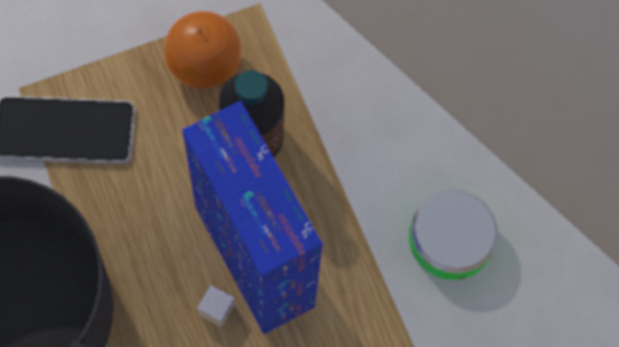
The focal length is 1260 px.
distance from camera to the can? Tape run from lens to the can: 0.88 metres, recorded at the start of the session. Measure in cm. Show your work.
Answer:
Depth = 88.0 cm (from the question)
So the depth is 88.0 cm.
